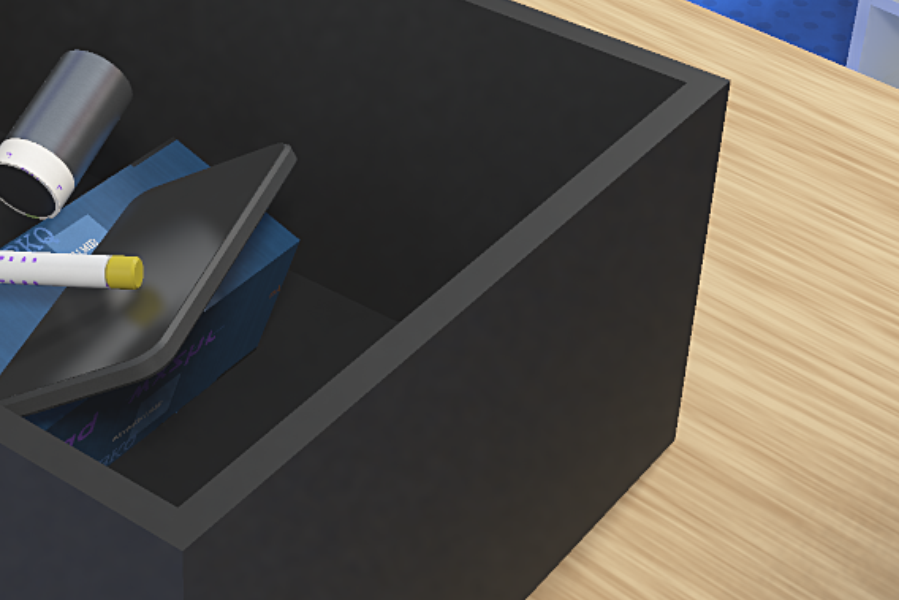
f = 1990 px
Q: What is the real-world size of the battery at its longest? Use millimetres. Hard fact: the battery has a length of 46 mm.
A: 46 mm
